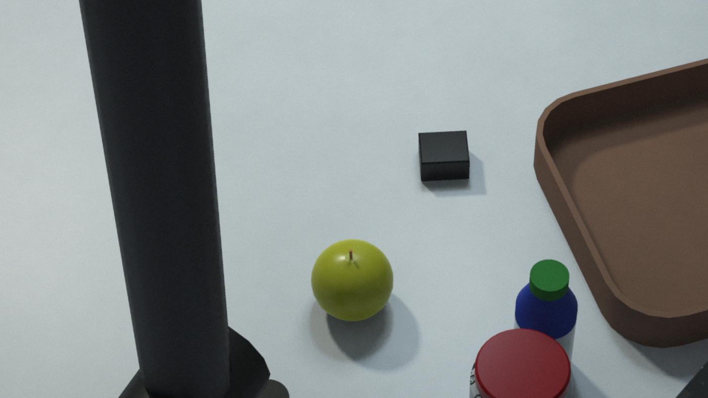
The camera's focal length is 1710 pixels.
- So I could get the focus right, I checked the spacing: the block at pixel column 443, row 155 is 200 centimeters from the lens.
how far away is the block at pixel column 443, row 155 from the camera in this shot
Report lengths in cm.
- 200 centimeters
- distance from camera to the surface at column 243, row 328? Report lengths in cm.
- About 190.1 centimeters
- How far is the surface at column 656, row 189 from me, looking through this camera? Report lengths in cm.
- About 199.8 centimeters
